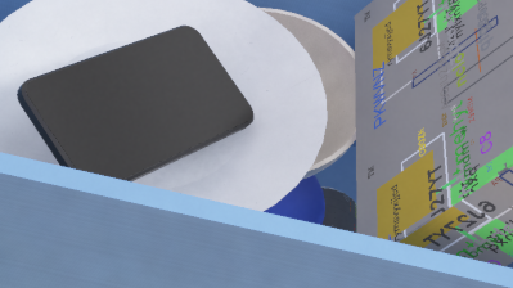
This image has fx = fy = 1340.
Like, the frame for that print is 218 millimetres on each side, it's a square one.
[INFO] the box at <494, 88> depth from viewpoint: 707 millimetres.
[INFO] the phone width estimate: 75 millimetres.
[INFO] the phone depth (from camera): 749 millimetres.
